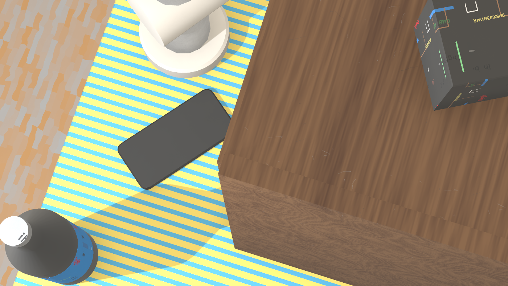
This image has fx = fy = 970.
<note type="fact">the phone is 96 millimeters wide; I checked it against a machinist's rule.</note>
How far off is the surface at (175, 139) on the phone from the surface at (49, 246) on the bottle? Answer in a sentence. Taking depth into account, the surface at (49, 246) on the bottle and the surface at (175, 139) on the phone are 384 millimeters apart.
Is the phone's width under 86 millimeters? no
